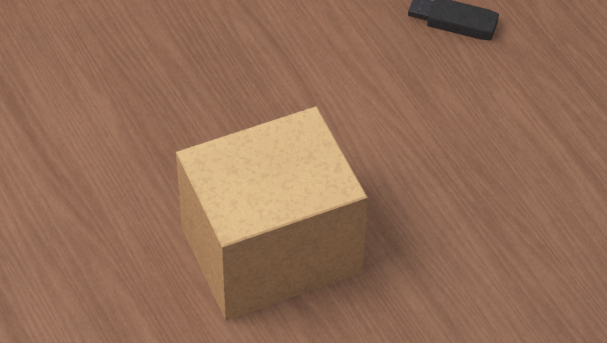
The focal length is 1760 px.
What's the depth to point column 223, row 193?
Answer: It's about 84.3 centimeters away.
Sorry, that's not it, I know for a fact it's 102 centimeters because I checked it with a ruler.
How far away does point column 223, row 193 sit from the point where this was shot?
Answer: 102 centimeters from the camera.
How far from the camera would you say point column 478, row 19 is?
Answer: The camera is 119.5 centimeters from point column 478, row 19.
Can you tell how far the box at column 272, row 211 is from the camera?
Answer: The camera is 101.2 centimeters from the box at column 272, row 211.
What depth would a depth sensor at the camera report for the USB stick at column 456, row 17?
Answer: The camera is 119.6 centimeters from the USB stick at column 456, row 17.
